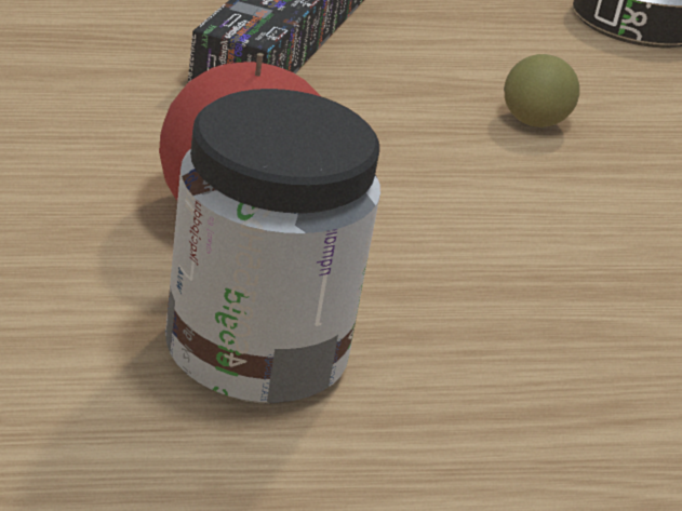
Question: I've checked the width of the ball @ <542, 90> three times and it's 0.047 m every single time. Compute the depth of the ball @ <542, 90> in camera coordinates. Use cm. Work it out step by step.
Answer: Actual size = 4.7 cm (as stated)
Edge pixels: (504, 90), (579, 90)
Apparent size = 579 - 504 = 75 px
Focal length: about 1280 px
Depth = focal length * actual size / apparent size = 1280 * 4.7 / 75 = 80.2 cm
